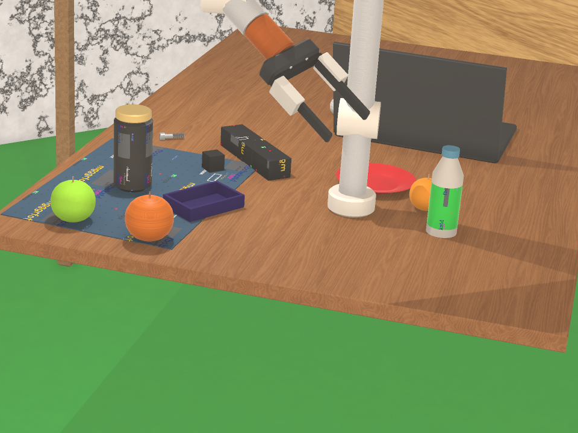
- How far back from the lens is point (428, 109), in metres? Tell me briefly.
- The camera is 2.5 metres from point (428, 109).
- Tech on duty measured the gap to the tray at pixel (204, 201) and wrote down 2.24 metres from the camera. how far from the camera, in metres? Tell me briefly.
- It's 2.24 metres, as stated.
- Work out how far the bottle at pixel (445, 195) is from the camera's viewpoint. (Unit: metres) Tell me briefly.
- 2.14 metres.
